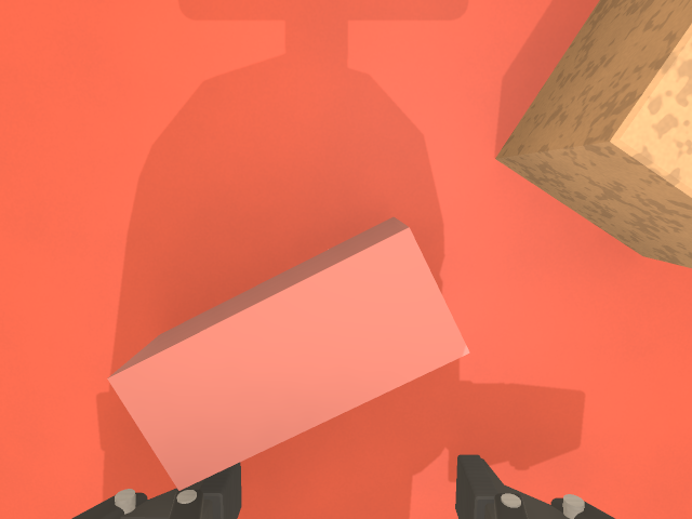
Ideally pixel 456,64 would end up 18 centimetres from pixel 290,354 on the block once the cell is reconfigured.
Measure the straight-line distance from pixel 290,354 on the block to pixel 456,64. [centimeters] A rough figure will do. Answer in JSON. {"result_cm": 9}
